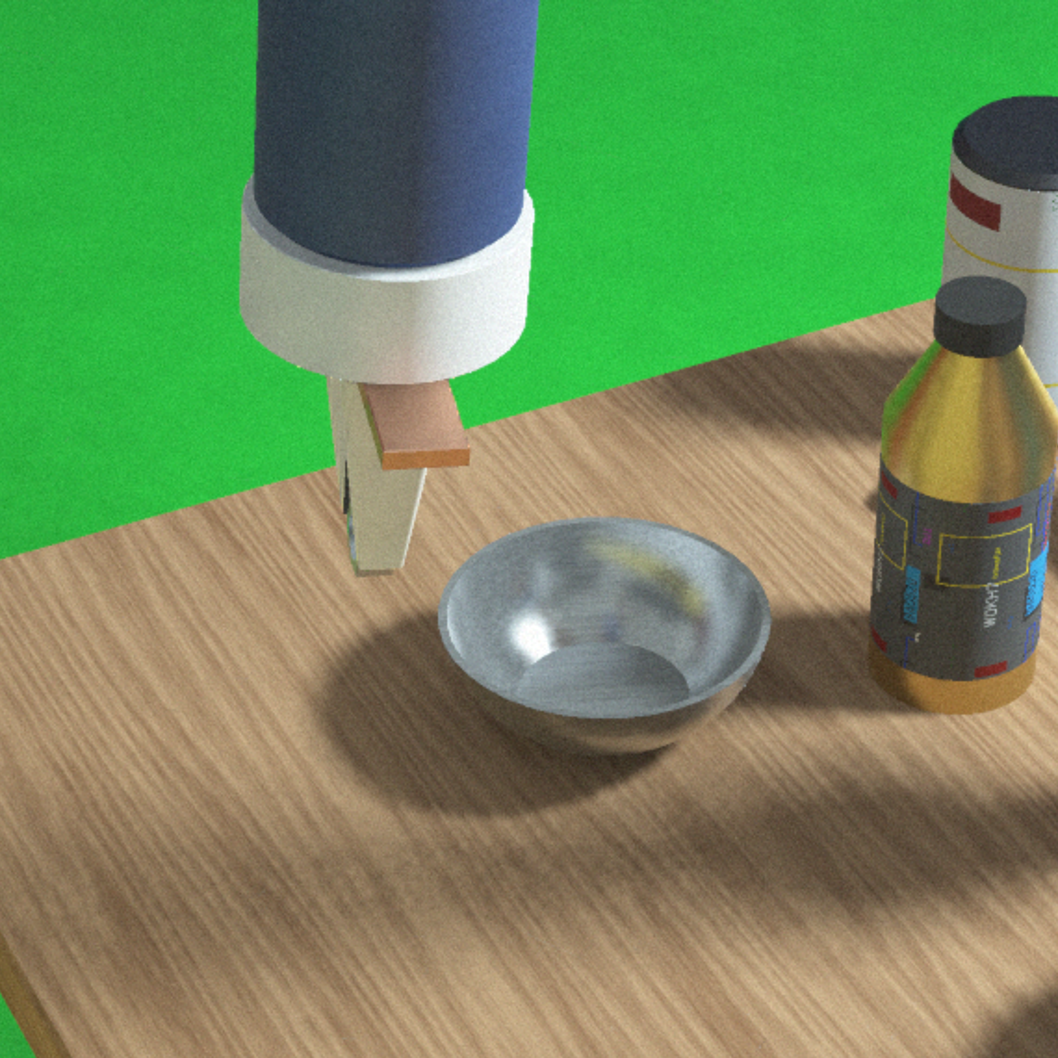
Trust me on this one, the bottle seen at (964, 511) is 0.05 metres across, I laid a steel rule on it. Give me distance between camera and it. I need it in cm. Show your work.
Real span = 5.0 cm, as given
Endpoints: (878, 487), (1052, 503)
Span in pixels = √((1052 - 878)² + (503 - 487)²) = 175 px
Focal length ≈ 3720 px
Distance from the camera = focal length × real span / span in pixels = 3720 × 5.0 / 175 = 106.3 cm
